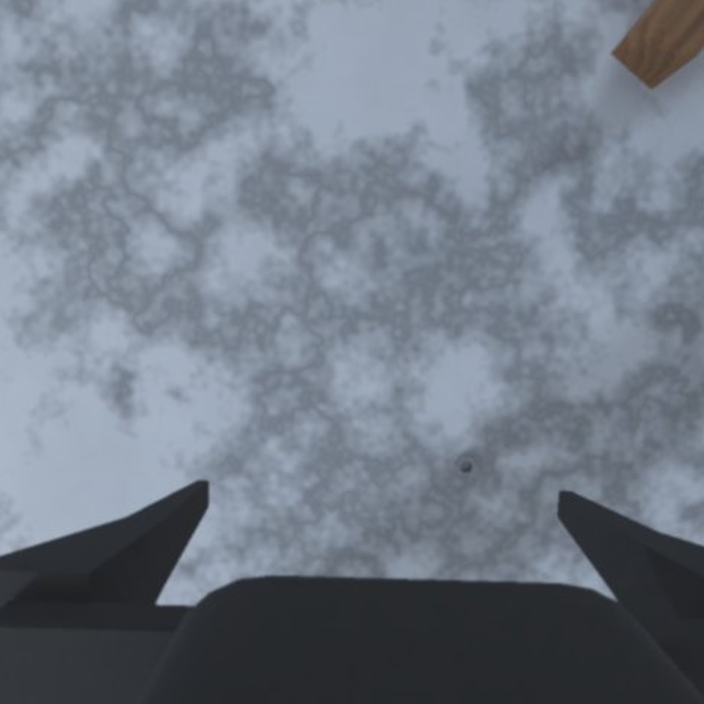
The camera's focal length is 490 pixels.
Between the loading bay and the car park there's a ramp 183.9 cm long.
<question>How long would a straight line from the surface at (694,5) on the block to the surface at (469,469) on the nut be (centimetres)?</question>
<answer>roughly 23.9 centimetres</answer>
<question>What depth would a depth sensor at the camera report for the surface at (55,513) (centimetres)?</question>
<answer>roughly 26.7 centimetres</answer>
